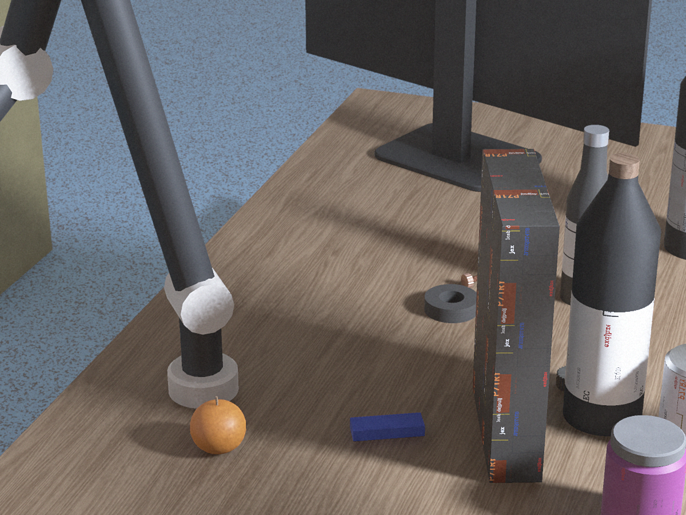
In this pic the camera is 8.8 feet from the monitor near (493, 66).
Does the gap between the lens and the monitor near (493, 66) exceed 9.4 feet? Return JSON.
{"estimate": false}
